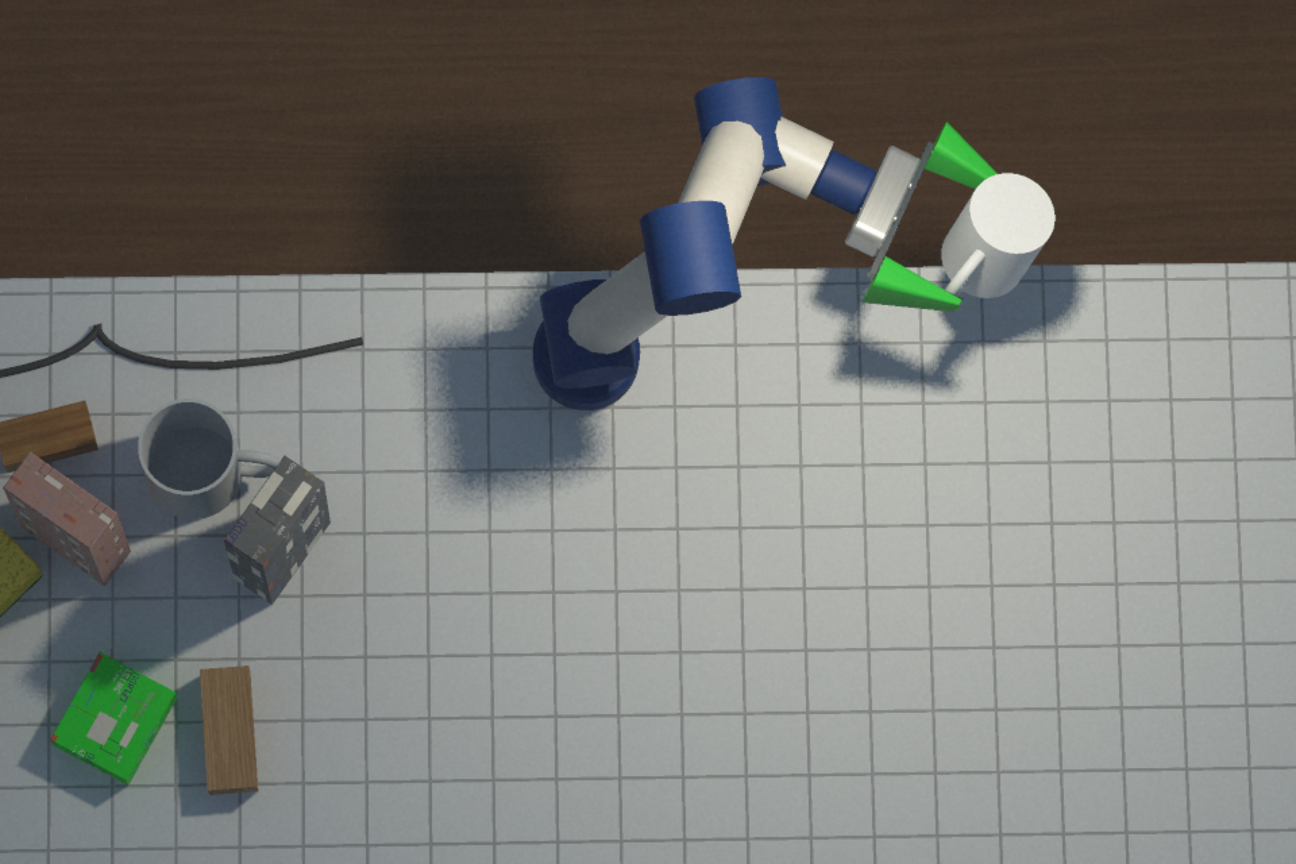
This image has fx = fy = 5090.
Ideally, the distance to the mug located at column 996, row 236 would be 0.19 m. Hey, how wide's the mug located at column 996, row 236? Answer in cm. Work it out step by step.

Distance from the camera ~ 415.8 cm
Endpoints: (958, 216), (1031, 262)
Apparent size = sqrt((1031 - 958)**2 + (262 - 216)**2) = 86 px
True size = distance from the camera * apparent size / focal length = 415.8 * 86 / 5090 = 7.0 cm
